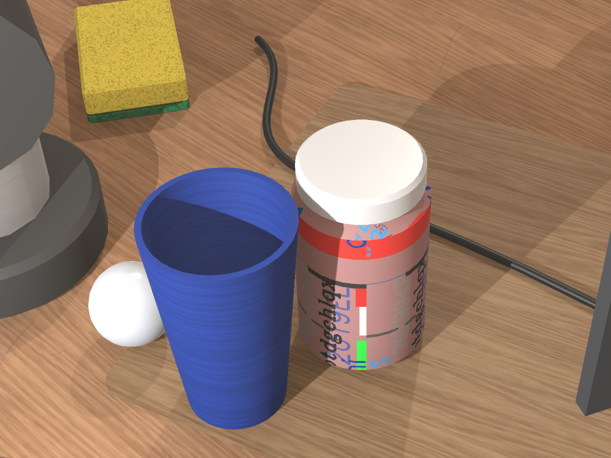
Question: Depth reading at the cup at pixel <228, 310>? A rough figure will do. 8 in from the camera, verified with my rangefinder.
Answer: 8 in

